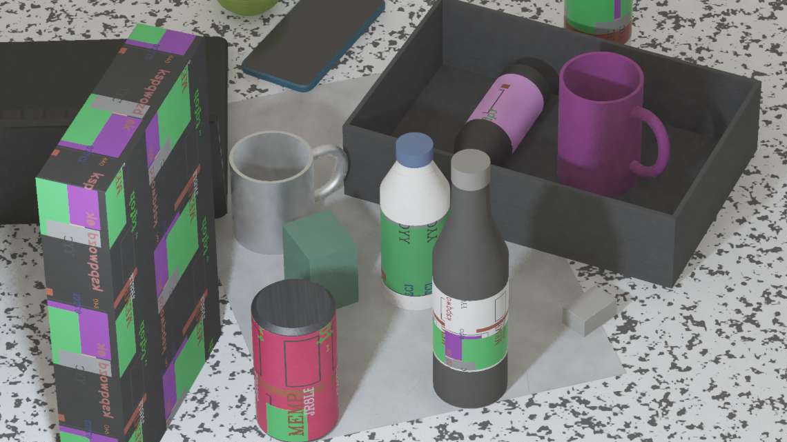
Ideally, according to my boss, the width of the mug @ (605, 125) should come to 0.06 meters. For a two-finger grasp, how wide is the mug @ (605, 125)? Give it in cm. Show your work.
Distance from the camera ≈ 316.0 cm
Endpoints: (559, 123), (663, 126)
Size in the image = sqrt((663 - 559)^2 + (126 - 123)^2) = 104 px
Focal length ≈ 3770 px
Physical size = distance from the camera * size in the image / focal length = 316.0 * 104 / 3770 = 8.7 cm
